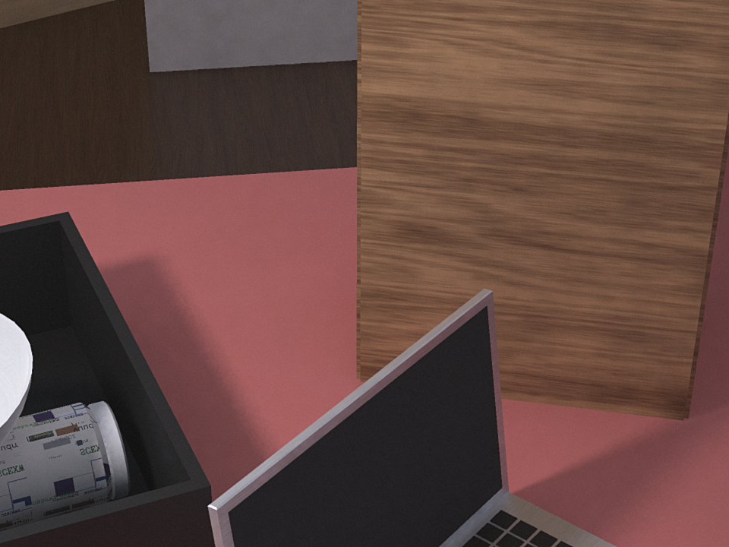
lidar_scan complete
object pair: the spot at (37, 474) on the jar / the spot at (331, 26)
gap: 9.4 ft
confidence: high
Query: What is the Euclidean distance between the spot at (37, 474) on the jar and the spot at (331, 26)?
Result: Straight line: 9.4 ft.
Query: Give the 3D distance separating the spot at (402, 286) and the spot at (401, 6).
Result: 1 ft
